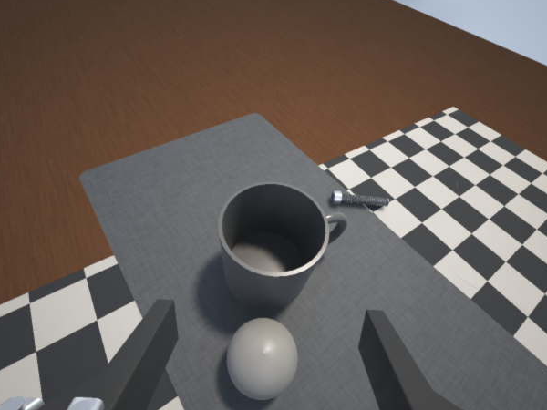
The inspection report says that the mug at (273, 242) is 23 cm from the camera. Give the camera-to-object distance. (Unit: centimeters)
23 cm
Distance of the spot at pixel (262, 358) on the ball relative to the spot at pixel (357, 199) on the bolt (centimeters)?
18 cm
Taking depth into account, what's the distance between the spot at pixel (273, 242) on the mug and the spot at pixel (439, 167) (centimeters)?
25 cm
